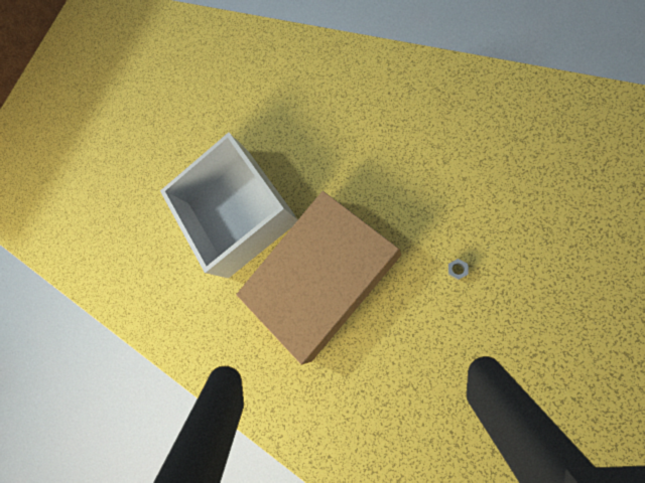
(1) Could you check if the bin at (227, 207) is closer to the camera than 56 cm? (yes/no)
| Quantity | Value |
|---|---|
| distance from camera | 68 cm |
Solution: No.
